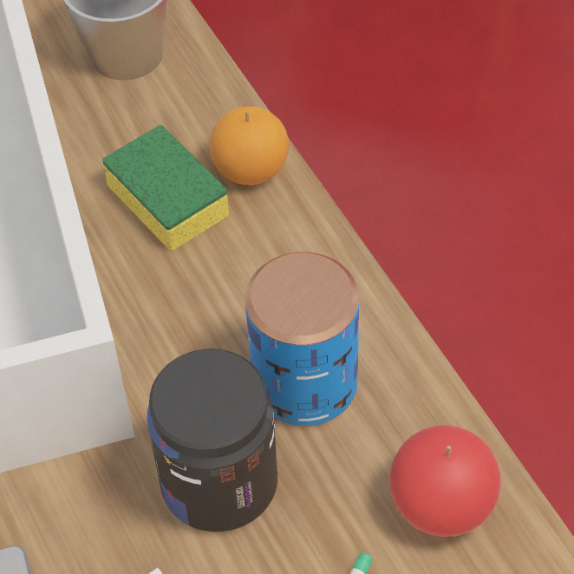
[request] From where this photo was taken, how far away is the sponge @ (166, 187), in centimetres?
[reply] 113 centimeters.
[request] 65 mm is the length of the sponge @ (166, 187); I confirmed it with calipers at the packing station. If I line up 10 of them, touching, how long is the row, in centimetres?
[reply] 65 centimeters.
